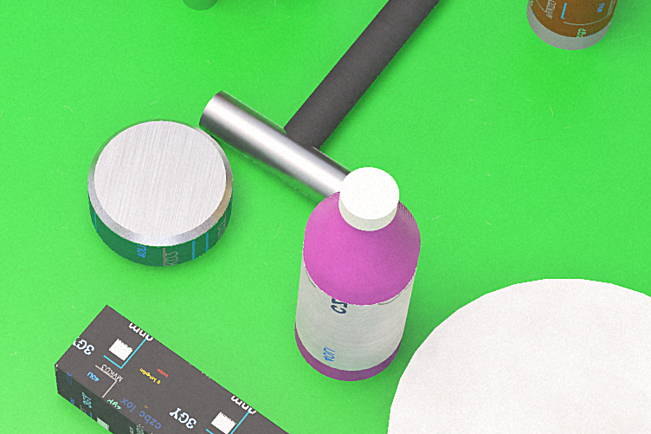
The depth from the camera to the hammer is 1338 millimetres.
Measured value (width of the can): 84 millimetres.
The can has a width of 84 millimetres.
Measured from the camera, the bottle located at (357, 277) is 1155 millimetres away.
